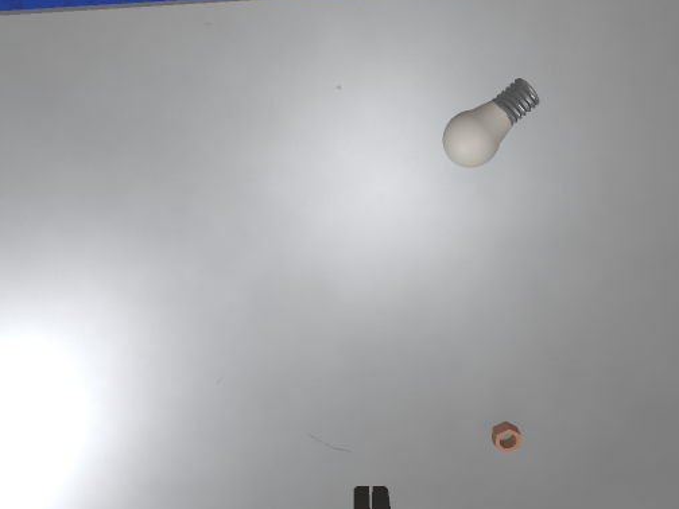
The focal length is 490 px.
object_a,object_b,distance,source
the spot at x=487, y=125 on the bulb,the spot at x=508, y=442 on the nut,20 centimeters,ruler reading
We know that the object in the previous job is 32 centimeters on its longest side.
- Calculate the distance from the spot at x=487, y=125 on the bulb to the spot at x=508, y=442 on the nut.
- 20 centimeters
